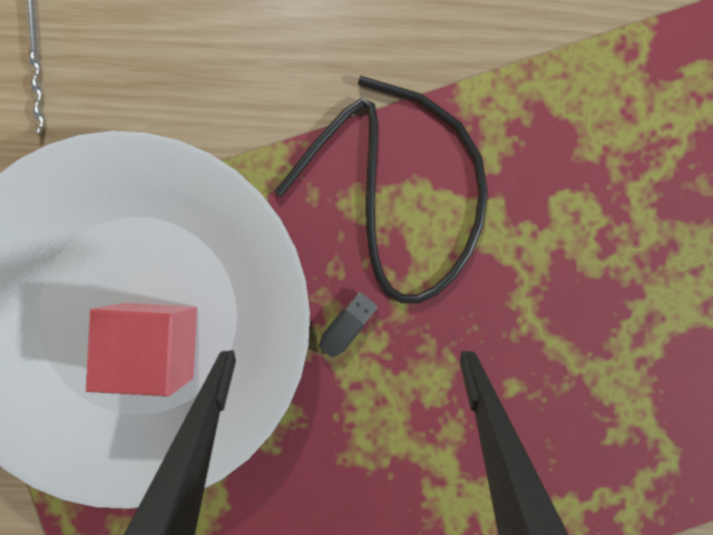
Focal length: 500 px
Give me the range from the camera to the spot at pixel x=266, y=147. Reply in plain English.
The spot at pixel x=266, y=147 sits 26 centimetres from the camera.
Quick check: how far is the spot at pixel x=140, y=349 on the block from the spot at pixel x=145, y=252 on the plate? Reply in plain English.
The segment joining the spot at pixel x=140, y=349 on the block and the spot at pixel x=145, y=252 on the plate has a length of 6 centimetres.
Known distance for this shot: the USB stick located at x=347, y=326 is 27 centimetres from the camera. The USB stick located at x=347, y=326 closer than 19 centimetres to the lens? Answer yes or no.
no
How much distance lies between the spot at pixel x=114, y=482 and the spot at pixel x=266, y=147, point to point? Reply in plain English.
The segment joining the spot at pixel x=114, y=482 and the spot at pixel x=266, y=147 has a length of 19 centimetres.
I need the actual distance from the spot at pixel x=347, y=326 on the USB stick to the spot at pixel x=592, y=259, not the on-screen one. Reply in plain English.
From the spot at pixel x=347, y=326 on the USB stick to the spot at pixel x=592, y=259 it is 14 centimetres.
